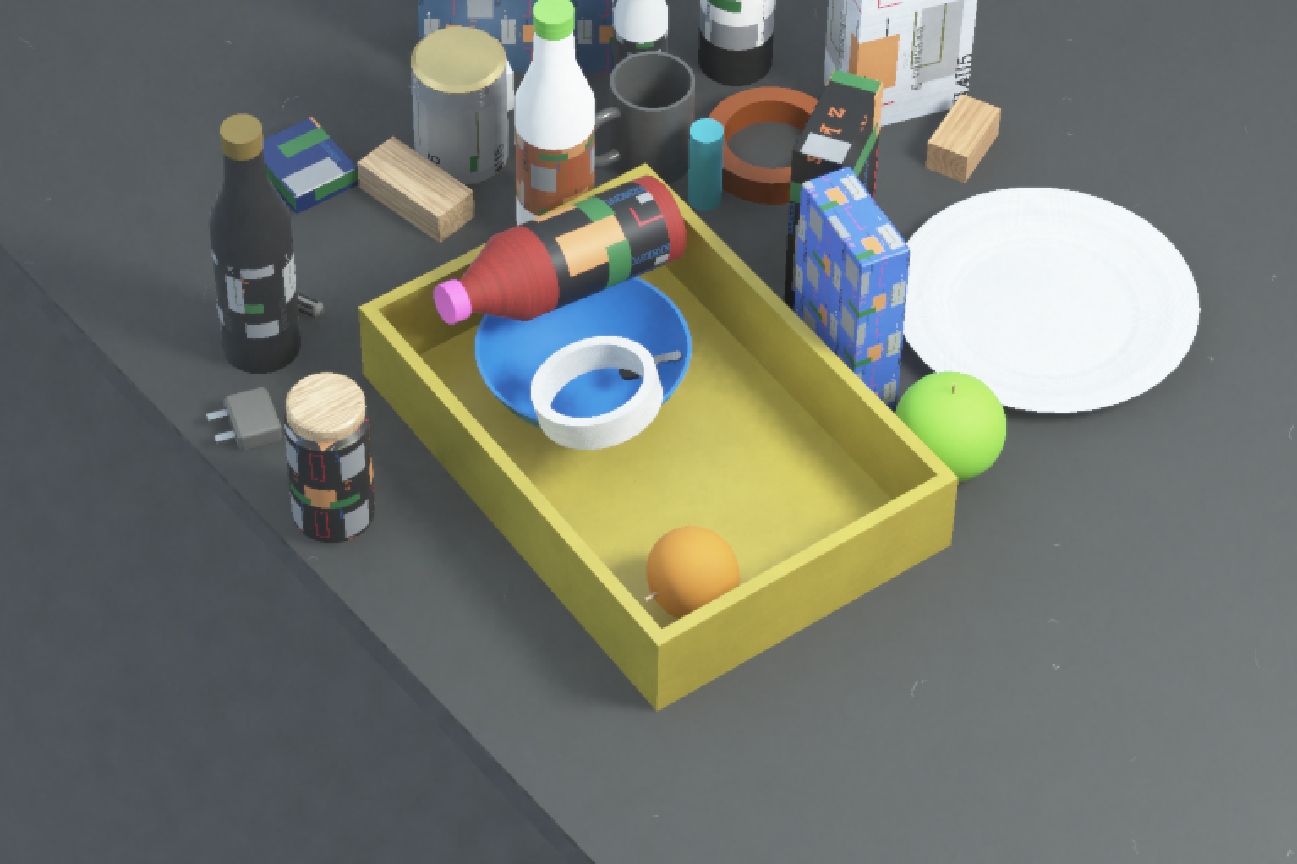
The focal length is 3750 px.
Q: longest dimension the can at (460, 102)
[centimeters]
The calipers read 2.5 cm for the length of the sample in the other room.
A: 12 cm, roughly.
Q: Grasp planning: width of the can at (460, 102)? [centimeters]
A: Maybe 7 cm.
